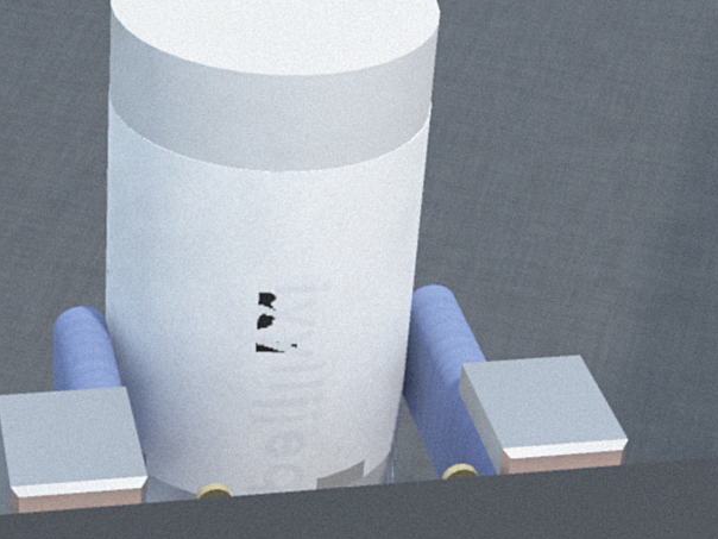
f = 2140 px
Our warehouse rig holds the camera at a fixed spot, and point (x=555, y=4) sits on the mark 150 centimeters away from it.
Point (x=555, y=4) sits 150 centimeters from the camera.
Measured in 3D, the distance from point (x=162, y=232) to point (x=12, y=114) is 117 centimeters.
